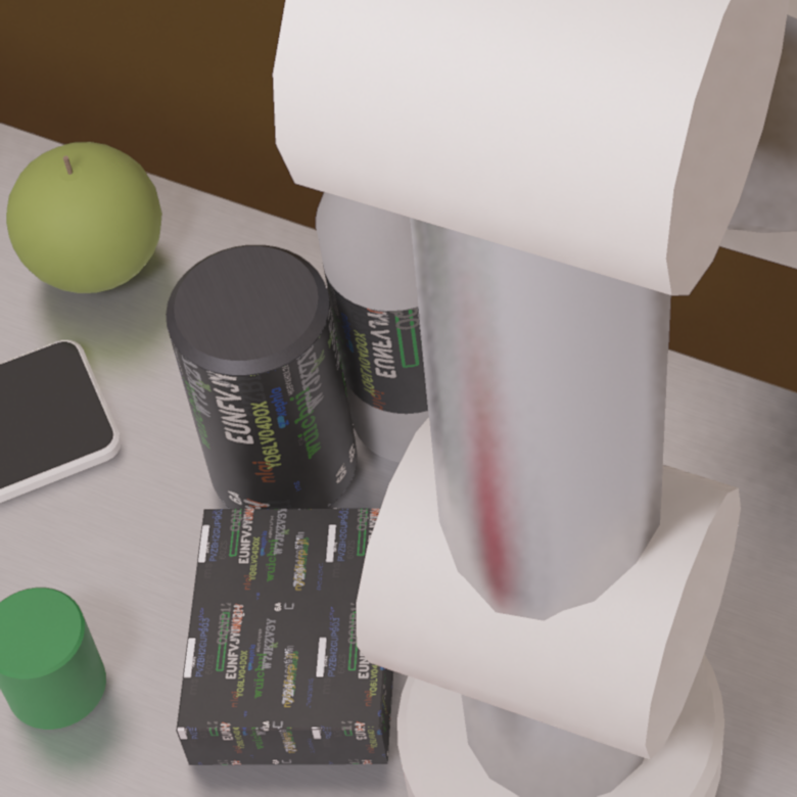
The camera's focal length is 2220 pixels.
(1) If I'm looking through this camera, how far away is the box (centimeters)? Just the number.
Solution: 90.3
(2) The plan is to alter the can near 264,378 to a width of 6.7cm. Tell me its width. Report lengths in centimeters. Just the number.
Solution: 6.4
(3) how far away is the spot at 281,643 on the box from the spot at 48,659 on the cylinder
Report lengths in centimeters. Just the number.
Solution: 9.2
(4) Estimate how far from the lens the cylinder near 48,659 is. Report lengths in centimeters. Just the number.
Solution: 88.3
